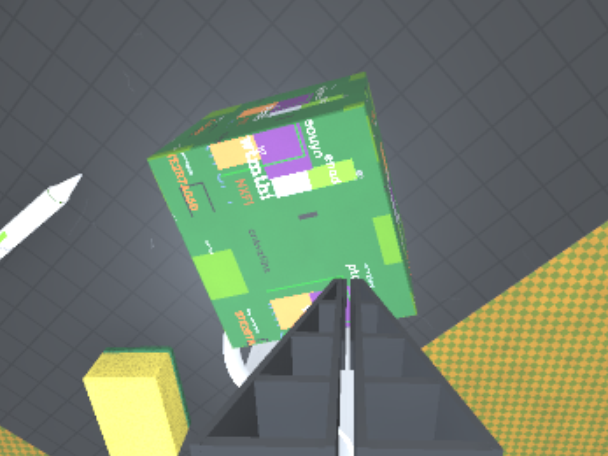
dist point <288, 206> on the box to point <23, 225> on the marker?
0.226 m.

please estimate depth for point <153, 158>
0.214 m.

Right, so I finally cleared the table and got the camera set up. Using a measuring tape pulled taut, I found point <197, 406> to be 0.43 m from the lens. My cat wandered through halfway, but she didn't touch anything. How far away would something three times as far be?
1.29 m.

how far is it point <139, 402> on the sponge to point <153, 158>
0.243 m.

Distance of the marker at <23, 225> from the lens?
0.344 m.

